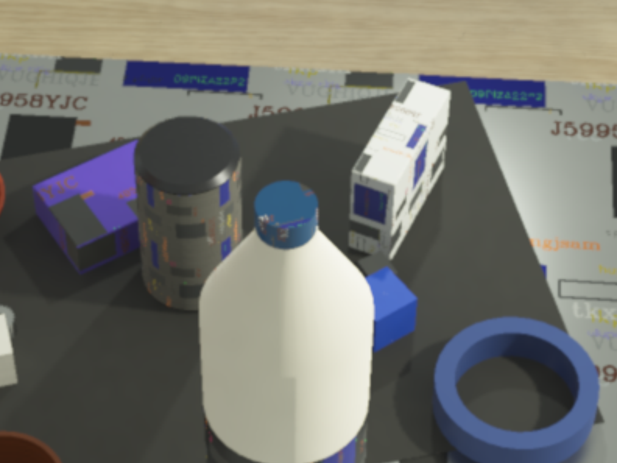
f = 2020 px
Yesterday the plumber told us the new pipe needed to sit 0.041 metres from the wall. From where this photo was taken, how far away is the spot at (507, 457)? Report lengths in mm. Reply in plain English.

The z-distance from the camera to the spot at (507, 457) is 1229 millimetres.

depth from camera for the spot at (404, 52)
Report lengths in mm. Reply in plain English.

The distance from the camera to the spot at (404, 52) is 2433 millimetres.

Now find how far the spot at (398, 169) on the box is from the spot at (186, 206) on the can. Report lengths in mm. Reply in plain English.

As the crow flies, the spot at (186, 206) on the can to the spot at (398, 169) on the box is 148 millimetres.

